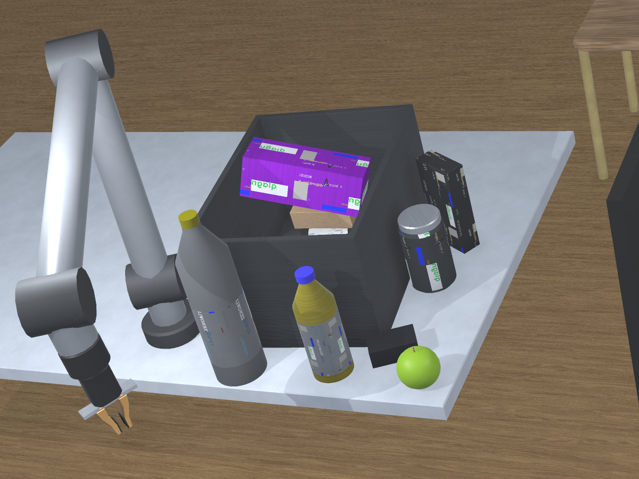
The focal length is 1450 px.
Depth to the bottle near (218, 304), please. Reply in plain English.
In camera coordinates, the bottle near (218, 304) has a depth of 2.27 meters.
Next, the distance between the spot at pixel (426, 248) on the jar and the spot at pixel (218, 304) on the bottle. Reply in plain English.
The 3D distance between the spot at pixel (426, 248) on the jar and the spot at pixel (218, 304) on the bottle comes to 0.36 meters.
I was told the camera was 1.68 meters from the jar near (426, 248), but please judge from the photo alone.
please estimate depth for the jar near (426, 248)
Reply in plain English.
The depth at the jar near (426, 248) is 2.38 meters.
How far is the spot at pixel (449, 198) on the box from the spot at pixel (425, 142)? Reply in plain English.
The distance from the spot at pixel (449, 198) on the box to the spot at pixel (425, 142) is 0.42 meters.
